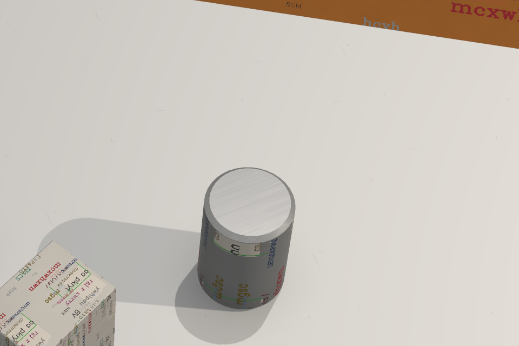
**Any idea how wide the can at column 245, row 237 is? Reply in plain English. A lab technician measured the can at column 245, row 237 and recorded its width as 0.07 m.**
0.07 m wide.

